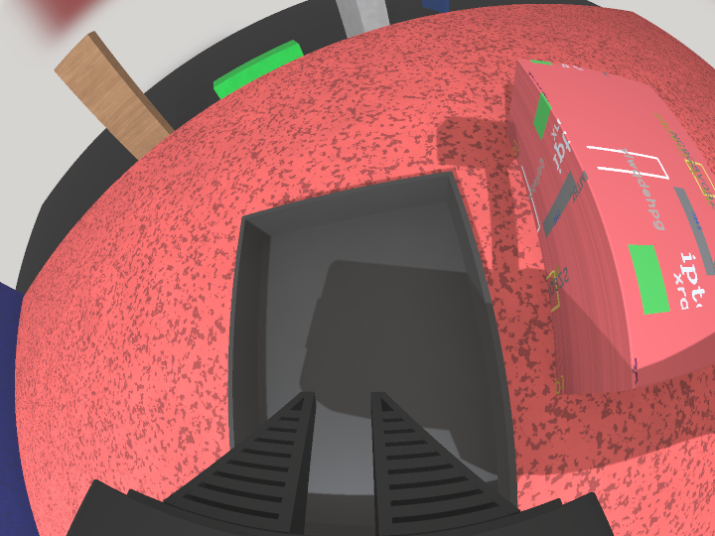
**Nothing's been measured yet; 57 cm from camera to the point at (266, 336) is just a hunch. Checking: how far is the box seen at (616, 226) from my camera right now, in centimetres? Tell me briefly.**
The camera is separated from the box seen at (616, 226) by 8 cm.

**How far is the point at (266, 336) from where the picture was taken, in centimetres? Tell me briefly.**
The distance from the camera to the point at (266, 336) is 16.7 cm.

